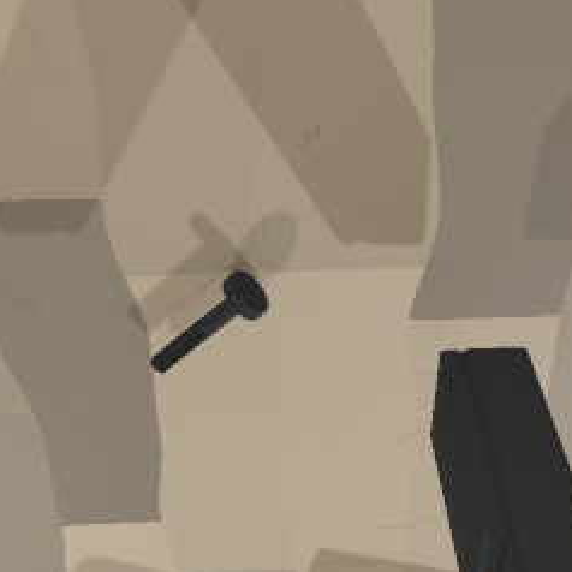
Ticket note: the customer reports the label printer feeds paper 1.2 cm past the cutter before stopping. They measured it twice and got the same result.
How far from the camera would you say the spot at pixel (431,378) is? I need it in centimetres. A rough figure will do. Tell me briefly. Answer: Roughly 13 cm from the viewpoint.
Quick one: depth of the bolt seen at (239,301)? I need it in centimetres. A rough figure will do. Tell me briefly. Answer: About 12 cm from the camera.
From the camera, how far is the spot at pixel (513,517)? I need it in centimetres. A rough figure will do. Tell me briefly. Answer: Estimated at 9 cm.
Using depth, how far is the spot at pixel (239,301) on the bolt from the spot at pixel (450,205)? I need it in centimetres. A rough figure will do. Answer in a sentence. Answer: My estimate is 3 cm.
